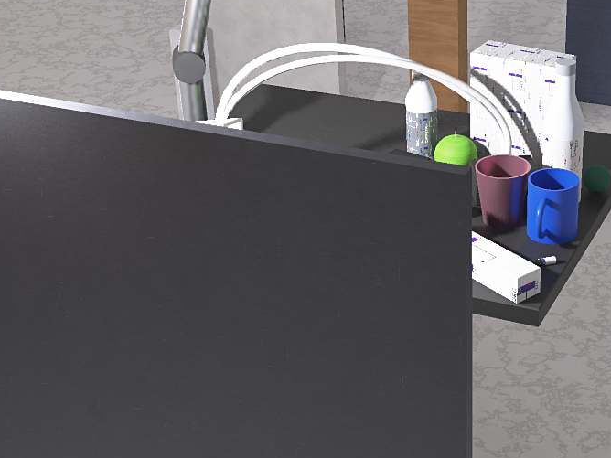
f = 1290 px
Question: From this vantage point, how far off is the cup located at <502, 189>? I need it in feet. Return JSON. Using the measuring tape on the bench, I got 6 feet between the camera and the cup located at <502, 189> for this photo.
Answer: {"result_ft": 6}

